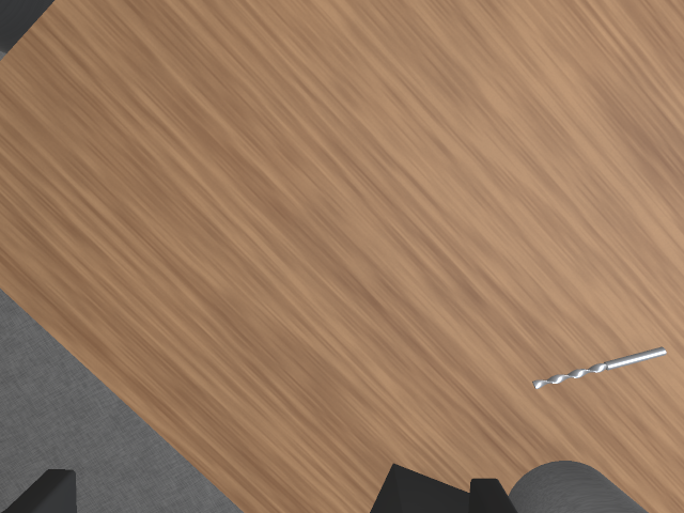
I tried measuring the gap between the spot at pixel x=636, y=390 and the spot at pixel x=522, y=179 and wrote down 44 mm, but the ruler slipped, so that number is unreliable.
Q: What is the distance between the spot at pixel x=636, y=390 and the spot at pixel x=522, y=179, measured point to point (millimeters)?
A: Roughly 105 mm.
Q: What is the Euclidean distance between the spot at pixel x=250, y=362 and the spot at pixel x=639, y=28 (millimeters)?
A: Roughly 205 mm.
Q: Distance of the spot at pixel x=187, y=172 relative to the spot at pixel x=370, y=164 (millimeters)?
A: Roughly 74 mm.
